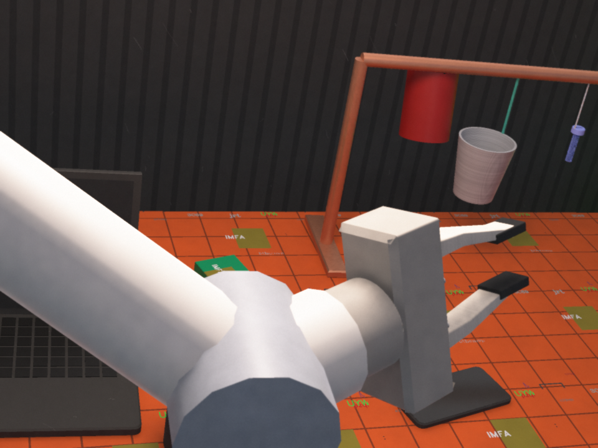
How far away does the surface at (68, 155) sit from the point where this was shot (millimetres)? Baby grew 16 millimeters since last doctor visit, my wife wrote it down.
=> 1731 millimeters
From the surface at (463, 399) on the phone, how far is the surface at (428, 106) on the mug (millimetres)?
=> 412 millimeters
